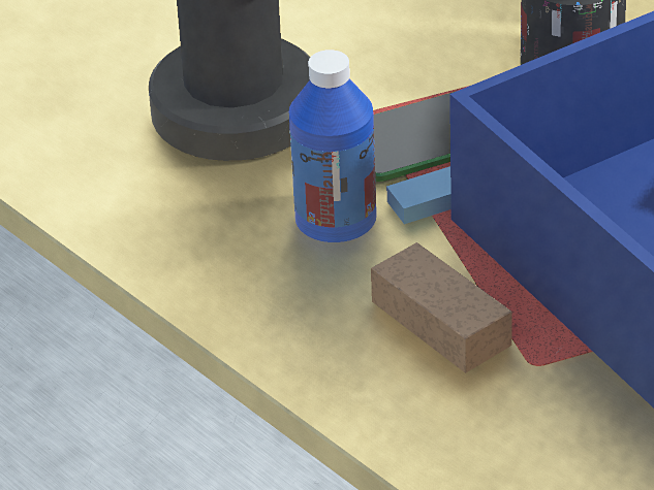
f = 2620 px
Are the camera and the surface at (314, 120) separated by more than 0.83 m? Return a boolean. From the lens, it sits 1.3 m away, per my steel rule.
True
